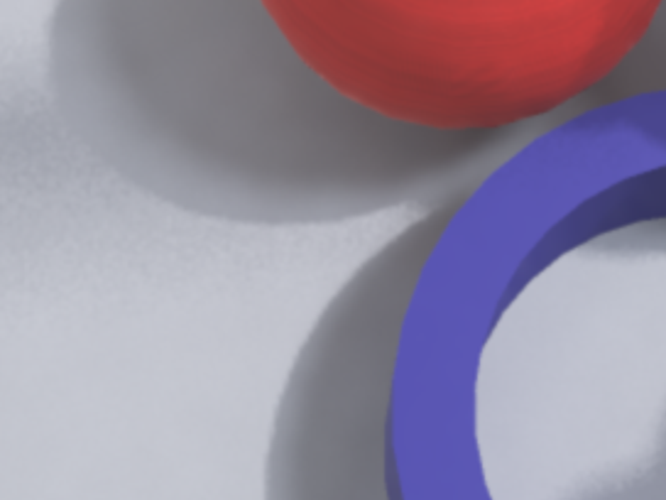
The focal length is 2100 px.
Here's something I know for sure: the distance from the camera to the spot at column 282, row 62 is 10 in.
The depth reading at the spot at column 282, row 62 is 10 in.
